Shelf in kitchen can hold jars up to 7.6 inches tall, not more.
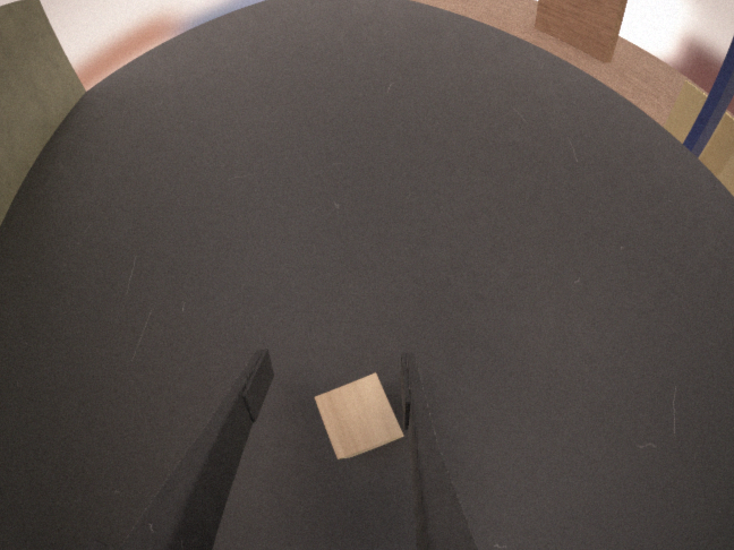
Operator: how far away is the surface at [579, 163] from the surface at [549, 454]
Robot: Straight line: 7.9 inches.
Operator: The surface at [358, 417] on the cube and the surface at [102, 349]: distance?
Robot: The distance is about 7.2 inches.
